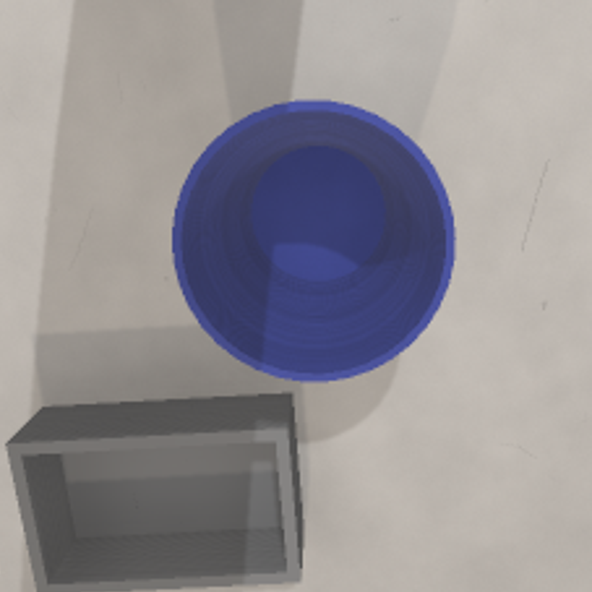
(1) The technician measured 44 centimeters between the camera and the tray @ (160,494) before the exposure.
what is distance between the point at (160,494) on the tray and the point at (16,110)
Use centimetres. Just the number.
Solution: 22.7
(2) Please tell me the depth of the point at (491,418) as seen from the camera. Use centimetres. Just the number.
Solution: 42.3
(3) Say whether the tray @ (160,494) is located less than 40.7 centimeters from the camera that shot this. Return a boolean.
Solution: false
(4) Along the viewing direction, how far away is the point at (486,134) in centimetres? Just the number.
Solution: 38.7
